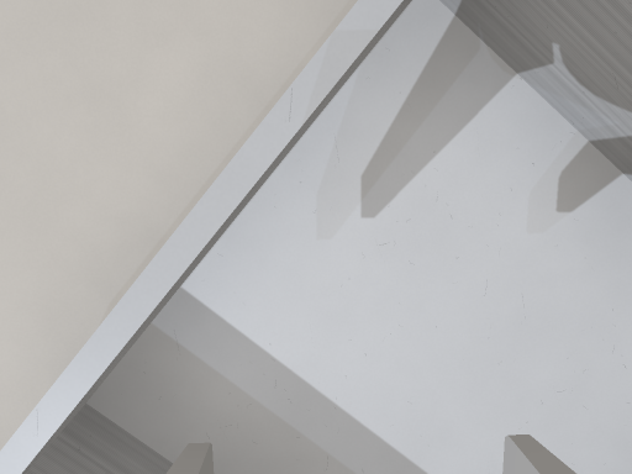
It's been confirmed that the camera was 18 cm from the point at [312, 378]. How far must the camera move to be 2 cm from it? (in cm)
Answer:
16 cm
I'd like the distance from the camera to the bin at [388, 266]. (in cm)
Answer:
Approx. 17.4 cm
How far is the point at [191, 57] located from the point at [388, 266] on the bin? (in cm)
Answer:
Approx. 10 cm
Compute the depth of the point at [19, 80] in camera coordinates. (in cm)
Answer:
Approx. 16.2 cm
